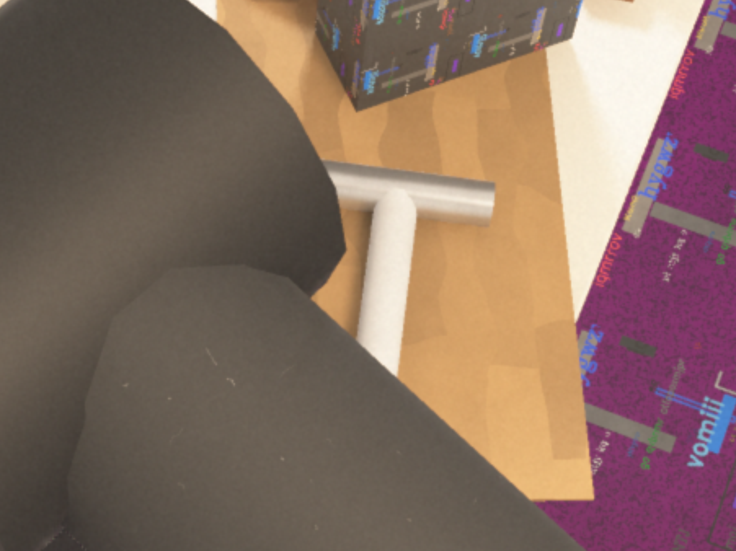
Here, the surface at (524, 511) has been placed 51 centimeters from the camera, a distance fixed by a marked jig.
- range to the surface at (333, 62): 142.2 centimeters.
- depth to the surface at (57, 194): 48.9 centimeters.
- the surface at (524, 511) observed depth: 51 centimeters.
